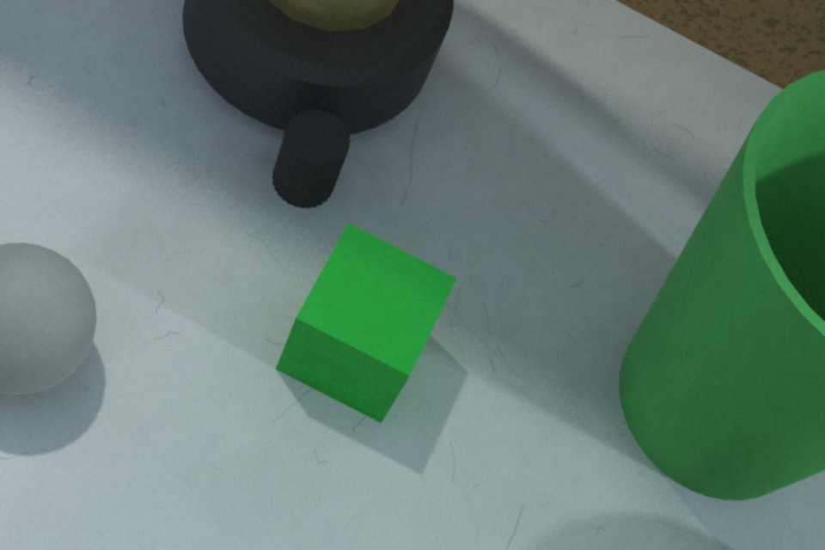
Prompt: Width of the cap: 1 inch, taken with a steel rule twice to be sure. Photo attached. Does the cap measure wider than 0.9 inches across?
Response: Yes

